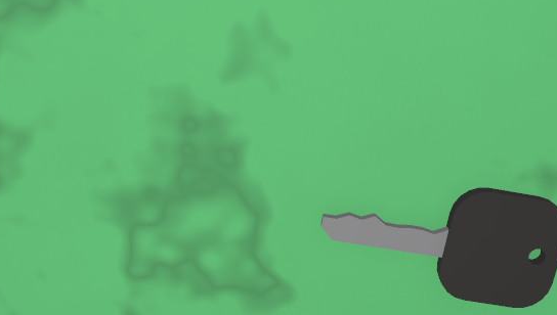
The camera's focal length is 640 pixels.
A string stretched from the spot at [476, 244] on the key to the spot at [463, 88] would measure 3.6 cm.
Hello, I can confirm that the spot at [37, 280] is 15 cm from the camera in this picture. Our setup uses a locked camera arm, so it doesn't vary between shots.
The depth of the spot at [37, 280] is 15 cm.
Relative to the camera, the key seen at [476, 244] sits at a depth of 14.1 cm.
